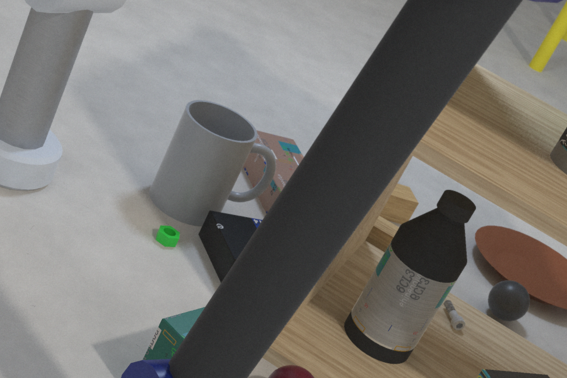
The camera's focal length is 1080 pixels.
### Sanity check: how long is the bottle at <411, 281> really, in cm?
16 centimeters

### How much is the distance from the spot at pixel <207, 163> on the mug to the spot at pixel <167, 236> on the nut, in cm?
8 centimeters

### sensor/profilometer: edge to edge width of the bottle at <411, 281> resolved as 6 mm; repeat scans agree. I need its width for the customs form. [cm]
Roughly 6 centimeters. The 6 mm figure must have the wrong number or unit.

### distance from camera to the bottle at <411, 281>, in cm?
91 centimeters

